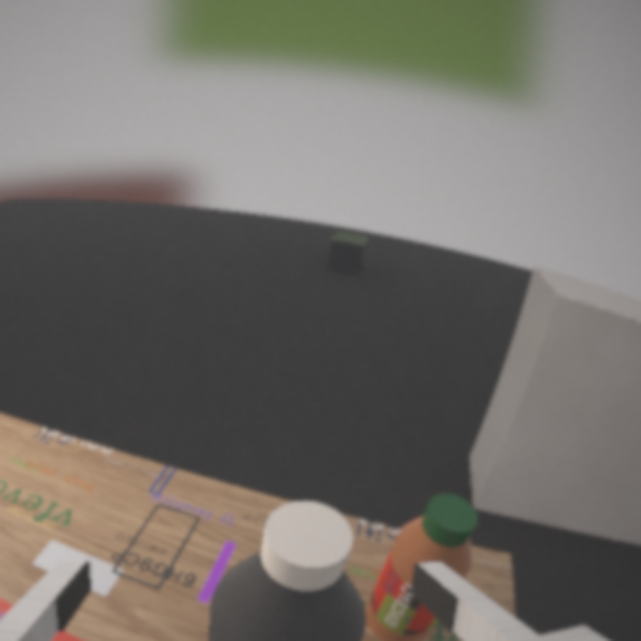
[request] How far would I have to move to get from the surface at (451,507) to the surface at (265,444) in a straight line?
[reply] 127 centimetres
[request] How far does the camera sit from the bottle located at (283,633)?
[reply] 14 centimetres
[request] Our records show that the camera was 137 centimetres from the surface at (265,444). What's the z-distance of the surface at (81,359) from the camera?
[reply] 166 centimetres
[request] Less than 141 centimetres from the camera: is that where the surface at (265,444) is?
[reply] yes
